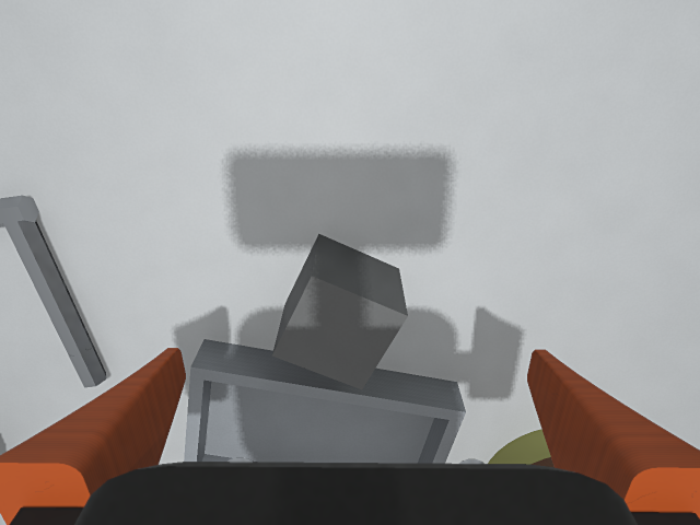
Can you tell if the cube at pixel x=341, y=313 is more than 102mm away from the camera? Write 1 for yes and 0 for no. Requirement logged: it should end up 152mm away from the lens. 1
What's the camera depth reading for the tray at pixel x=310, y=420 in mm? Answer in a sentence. The tray at pixel x=310, y=420 has a depth from the camera of 207mm.
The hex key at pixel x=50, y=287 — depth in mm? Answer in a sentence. The range from the camera to the hex key at pixel x=50, y=287 is 173mm.
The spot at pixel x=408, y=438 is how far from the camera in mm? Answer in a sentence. The z-distance from the camera to the spot at pixel x=408, y=438 is 211mm.
